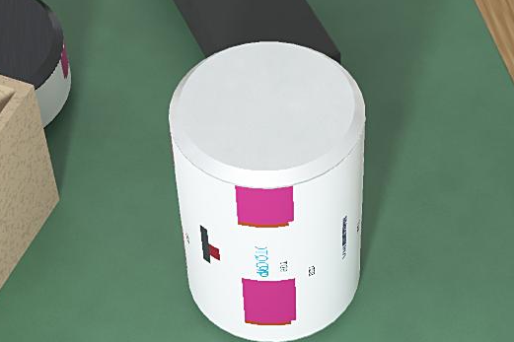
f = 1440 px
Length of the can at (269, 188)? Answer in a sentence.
The true length of the can at (269, 188), not its pixel size, is 4.9 inches.
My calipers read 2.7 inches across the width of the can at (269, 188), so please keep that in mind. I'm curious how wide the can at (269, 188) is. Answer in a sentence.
Width-wise, the can at (269, 188) comes in at 2.7 inches.
